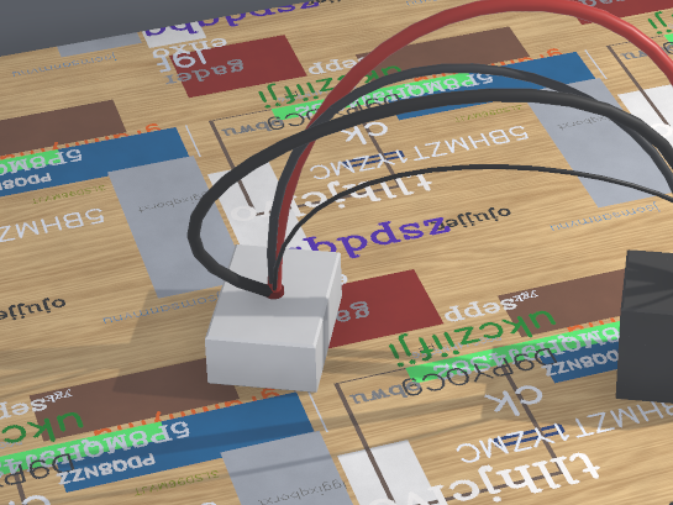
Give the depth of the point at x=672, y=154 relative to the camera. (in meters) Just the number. 1.72
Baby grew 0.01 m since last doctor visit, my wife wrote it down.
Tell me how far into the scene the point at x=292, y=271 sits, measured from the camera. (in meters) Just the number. 1.91
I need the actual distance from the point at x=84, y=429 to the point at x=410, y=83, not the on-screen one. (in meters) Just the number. 0.53
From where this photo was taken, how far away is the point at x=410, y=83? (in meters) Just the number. 2.21
